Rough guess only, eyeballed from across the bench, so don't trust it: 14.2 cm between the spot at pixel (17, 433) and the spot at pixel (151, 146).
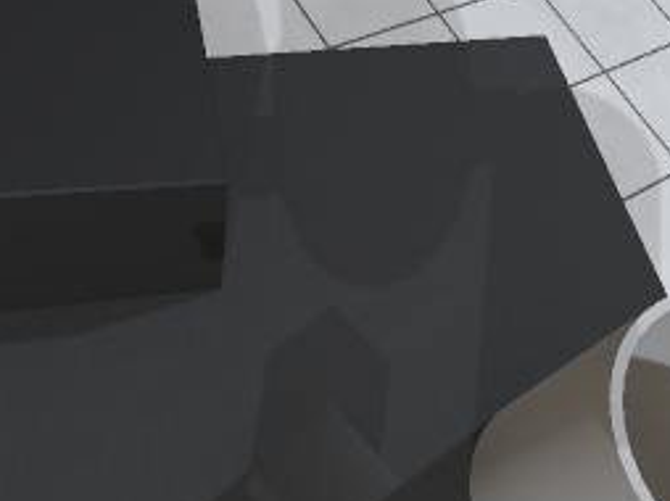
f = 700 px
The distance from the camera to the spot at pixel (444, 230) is 26.2 cm.
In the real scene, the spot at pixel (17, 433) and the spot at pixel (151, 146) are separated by 9.3 cm, point to point.
